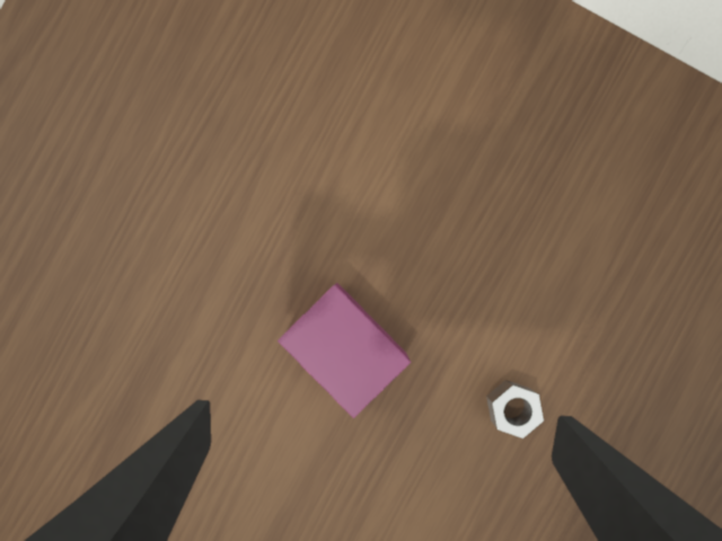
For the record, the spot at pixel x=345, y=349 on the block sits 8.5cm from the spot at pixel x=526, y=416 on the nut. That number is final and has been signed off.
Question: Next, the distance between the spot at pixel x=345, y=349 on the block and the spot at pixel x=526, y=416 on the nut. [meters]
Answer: 0.085

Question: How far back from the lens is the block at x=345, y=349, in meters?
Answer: 0.182

